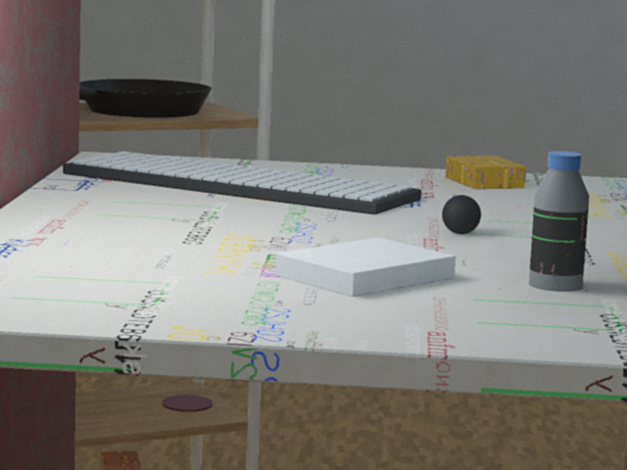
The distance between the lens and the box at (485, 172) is 2.1 meters.
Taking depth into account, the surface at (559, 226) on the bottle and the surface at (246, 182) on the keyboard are 0.5 meters apart.
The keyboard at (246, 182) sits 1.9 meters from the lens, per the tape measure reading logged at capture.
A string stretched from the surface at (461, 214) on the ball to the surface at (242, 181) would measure 0.3 meters.
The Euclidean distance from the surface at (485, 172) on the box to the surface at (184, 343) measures 0.8 meters.
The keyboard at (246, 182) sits 1.9 meters from the camera.
